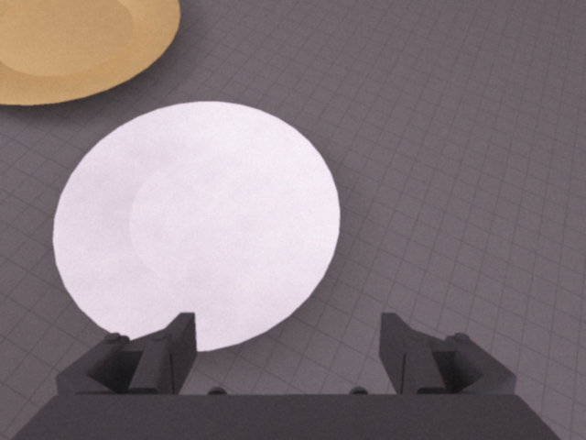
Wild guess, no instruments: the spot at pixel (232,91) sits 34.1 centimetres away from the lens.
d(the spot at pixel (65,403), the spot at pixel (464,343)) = 11 centimetres
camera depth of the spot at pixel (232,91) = 28.5 centimetres
